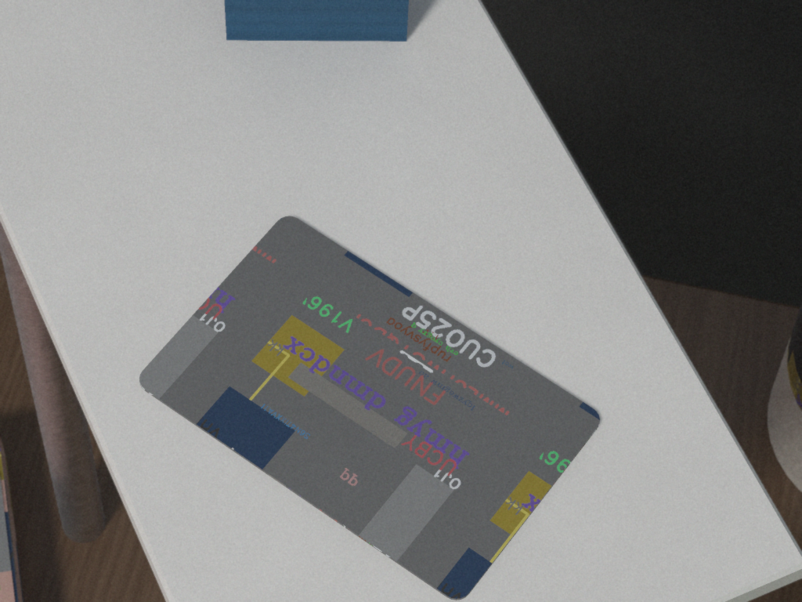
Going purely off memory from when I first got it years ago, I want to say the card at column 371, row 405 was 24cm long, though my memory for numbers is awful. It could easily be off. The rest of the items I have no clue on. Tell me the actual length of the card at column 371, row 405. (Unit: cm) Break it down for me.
Distance ≈ 50.7 cm
Edges: (213, 293), (532, 511)
Size in pixels = sqrt((532 - 213)^2 + (511 - 293)^2) = 386 px
Focal length ≈ 2370 px
Real size = distance * size in pixels / focal length = 50.7 * 386 / 2370 = 8.3 cm
